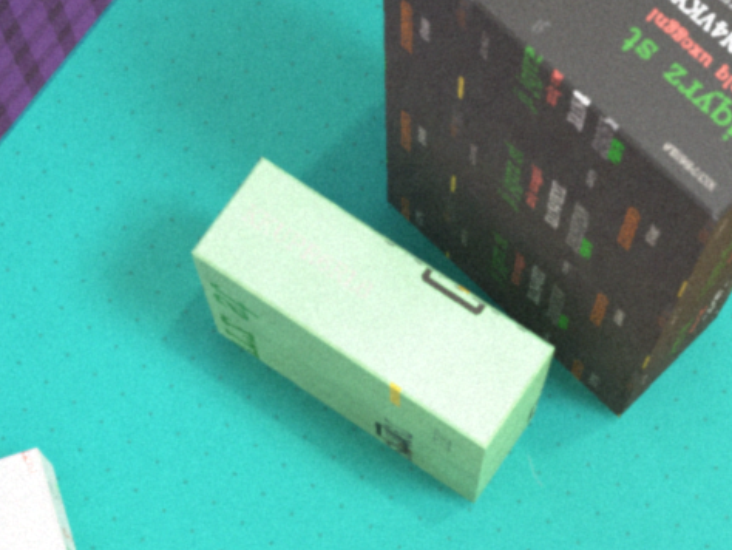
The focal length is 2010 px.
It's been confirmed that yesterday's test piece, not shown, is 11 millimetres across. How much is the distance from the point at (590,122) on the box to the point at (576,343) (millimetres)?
My estimate is 136 millimetres.
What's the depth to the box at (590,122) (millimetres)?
377 millimetres, roughly.
